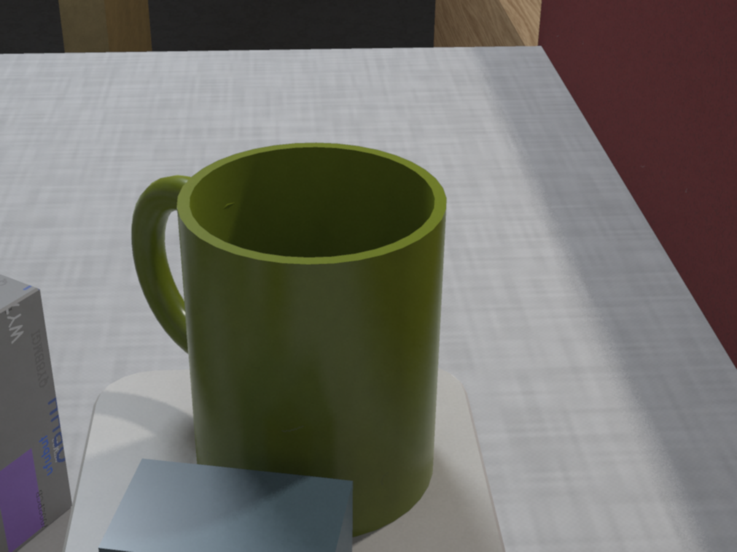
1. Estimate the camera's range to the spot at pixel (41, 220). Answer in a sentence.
It's about 642 mm away.
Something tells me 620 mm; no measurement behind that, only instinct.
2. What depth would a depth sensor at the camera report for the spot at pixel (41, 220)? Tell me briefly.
Maybe 642 mm.
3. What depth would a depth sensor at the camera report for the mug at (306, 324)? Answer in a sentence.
I'd say 273 mm.
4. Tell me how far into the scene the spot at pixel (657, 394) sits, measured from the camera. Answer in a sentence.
It's 511 mm away.
